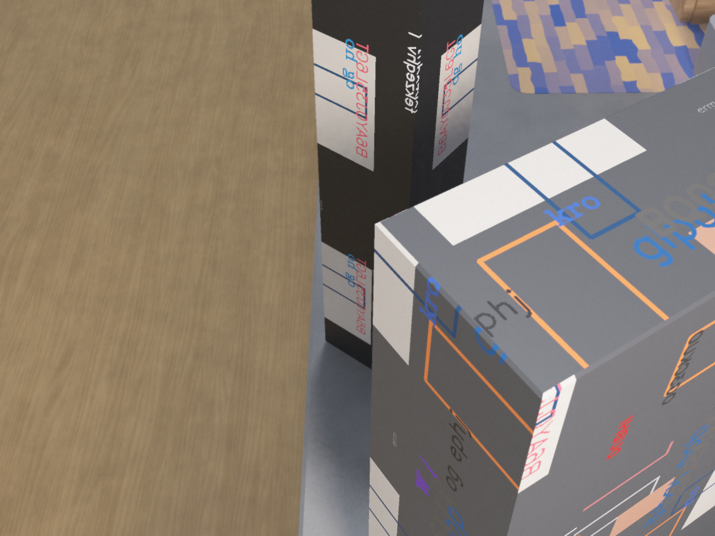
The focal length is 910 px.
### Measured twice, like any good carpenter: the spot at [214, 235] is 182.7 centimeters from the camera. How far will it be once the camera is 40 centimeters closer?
142.7 centimeters.

